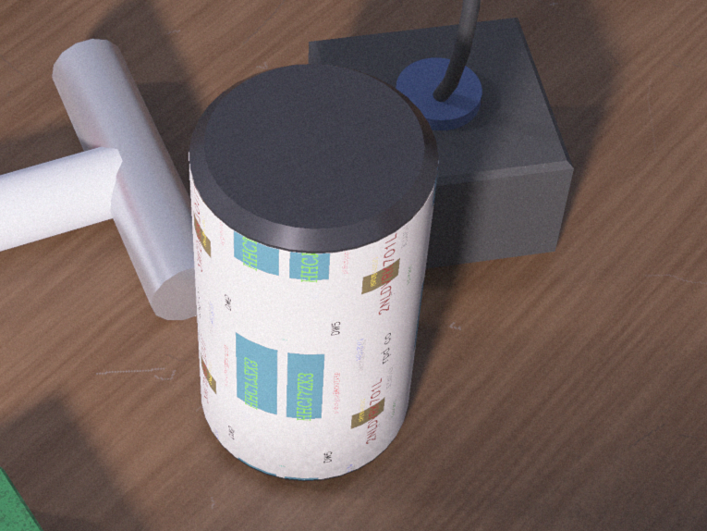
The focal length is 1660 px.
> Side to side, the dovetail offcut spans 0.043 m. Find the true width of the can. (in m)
0.064 m
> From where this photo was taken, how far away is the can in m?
0.423 m
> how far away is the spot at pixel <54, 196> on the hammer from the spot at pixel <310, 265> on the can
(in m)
0.156 m
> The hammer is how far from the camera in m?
0.553 m
